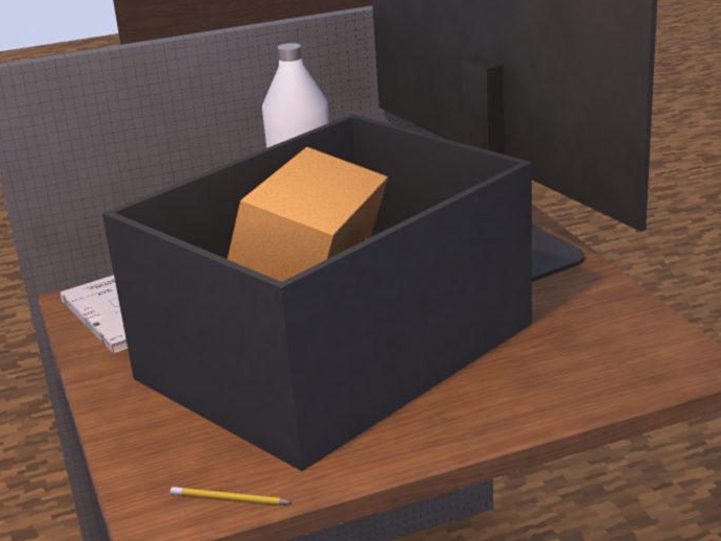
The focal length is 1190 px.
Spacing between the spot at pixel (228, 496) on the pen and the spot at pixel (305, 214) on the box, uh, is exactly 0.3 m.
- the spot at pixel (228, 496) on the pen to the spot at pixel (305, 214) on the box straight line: 0.3 m
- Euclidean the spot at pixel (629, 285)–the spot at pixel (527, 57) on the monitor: 0.3 m
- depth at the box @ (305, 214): 1.3 m
